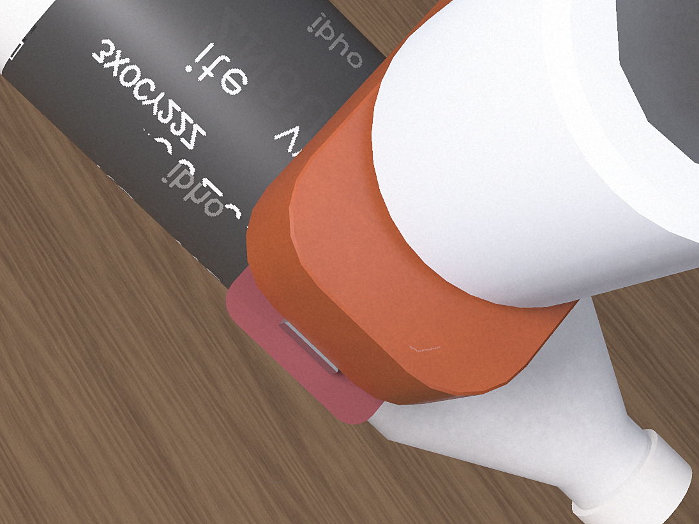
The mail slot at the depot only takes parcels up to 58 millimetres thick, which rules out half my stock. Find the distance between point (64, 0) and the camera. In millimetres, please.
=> 339
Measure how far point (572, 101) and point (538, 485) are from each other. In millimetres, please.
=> 1090
